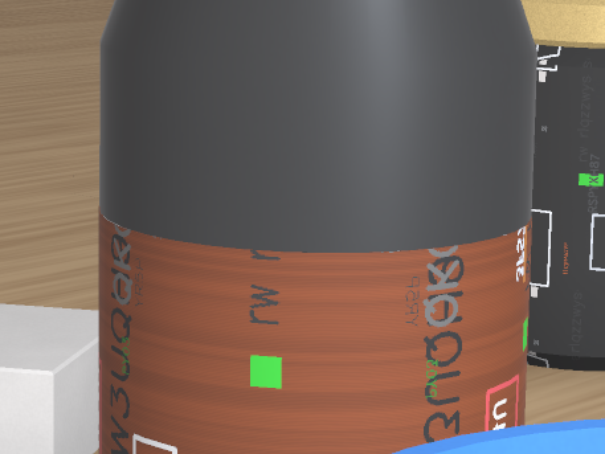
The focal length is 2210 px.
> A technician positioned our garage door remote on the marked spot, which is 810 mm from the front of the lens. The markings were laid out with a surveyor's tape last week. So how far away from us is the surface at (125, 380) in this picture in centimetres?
29.6
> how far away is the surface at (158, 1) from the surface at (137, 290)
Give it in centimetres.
3.8
